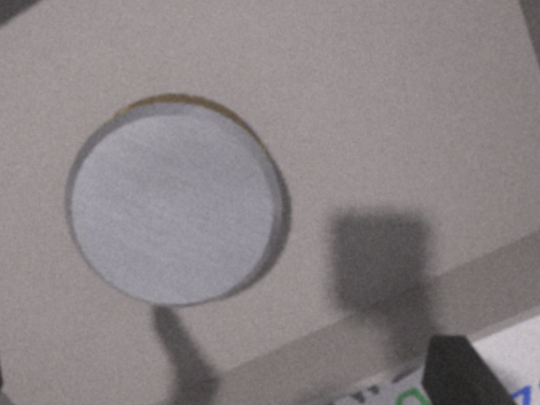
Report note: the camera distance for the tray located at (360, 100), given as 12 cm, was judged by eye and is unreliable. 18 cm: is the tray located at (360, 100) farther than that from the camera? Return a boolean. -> True
